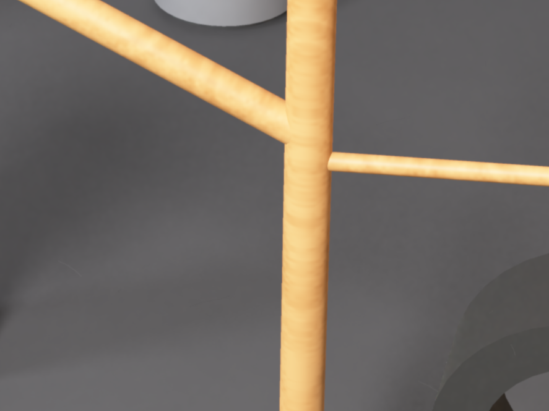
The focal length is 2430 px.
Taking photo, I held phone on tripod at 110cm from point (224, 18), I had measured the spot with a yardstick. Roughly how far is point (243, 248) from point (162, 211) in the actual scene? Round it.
I get 4cm.
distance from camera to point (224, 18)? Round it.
Depth: 110cm.
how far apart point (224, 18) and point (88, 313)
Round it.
I get 23cm.
